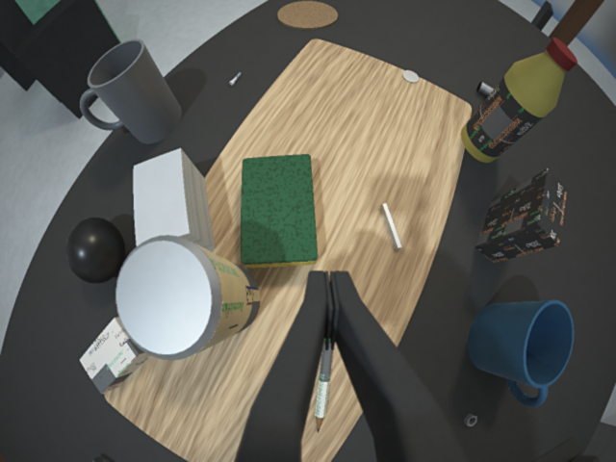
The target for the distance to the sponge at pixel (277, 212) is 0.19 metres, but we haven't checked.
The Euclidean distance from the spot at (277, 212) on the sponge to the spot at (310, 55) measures 0.241 metres.
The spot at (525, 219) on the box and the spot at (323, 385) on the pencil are 0.226 metres apart.
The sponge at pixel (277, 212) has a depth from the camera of 0.223 metres.
